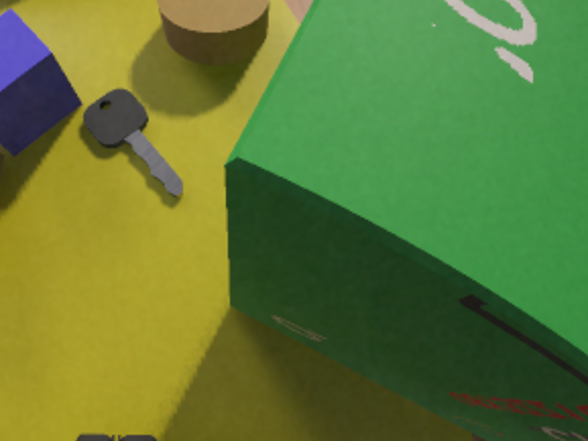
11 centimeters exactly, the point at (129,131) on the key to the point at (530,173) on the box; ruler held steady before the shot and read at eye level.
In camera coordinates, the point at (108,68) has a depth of 13 centimeters.
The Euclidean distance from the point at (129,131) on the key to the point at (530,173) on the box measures 11 centimeters.
